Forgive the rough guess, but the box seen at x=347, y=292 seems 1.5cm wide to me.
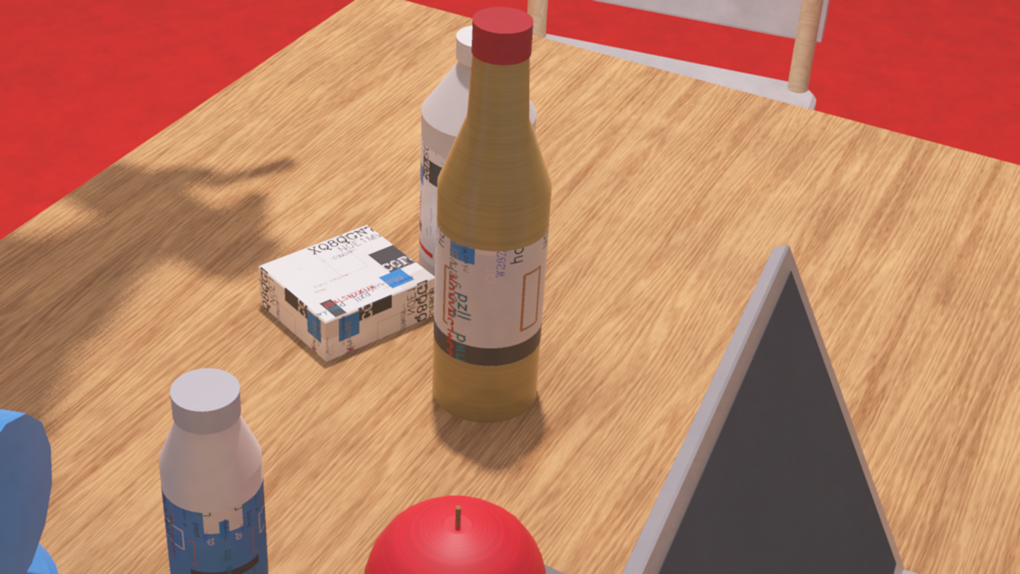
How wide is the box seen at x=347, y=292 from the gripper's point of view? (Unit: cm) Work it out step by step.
Distance from the camera ≈ 93.8 cm
Edges: (278, 319), (419, 265)
Apparent size = √((419 − 278)² + (319 − 265)²) = 151 px
Focal length ≈ 1570 px
Actual size = distance from the camera × apparent size ÷ focal length = 93.8 × 151 ÷ 1570 = 9.0 cm
